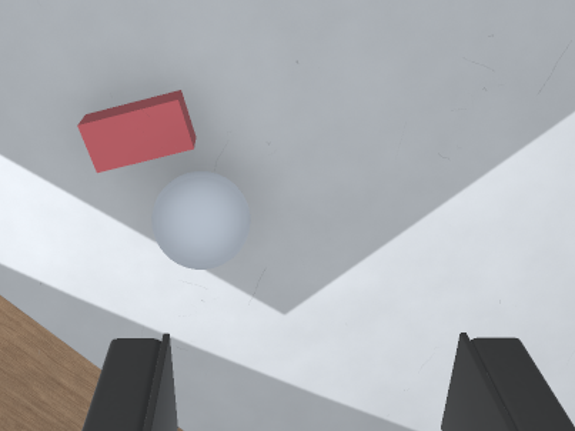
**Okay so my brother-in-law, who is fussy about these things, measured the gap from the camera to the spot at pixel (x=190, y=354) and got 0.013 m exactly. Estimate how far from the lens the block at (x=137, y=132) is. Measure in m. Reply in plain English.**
I'd say 0.366 m.

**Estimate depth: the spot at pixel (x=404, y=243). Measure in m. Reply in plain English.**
I'd say 0.449 m.

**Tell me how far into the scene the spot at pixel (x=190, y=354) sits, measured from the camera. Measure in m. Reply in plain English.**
It looks closer to 0.487 m, so I'd double-check that 0.013 m.

